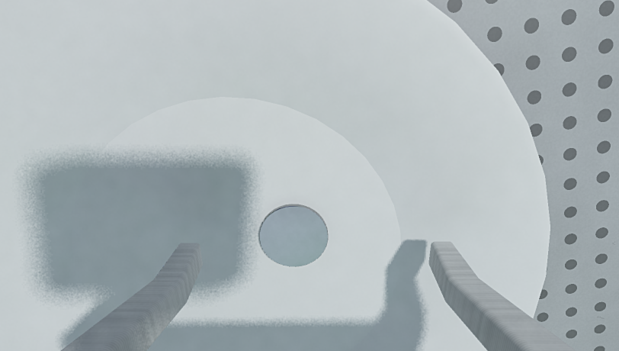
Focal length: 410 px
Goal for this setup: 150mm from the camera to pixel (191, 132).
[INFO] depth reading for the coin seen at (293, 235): 149mm
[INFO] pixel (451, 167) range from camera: 133mm
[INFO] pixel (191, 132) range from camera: 138mm
